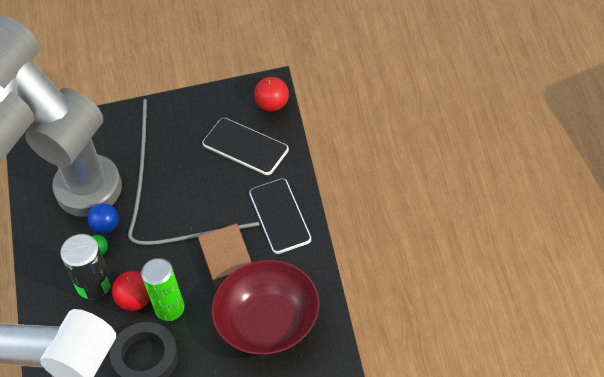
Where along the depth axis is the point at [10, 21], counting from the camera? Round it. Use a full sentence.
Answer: In camera coordinates, the point at [10, 21] has a depth of 2.2 m.
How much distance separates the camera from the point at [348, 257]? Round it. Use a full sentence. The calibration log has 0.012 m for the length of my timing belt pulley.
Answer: The camera sees the point at [348, 257] at a depth of 3.4 m.
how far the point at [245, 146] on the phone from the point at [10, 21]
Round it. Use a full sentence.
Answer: From the point at [245, 146] on the phone to the point at [10, 21] it is 0.5 m.
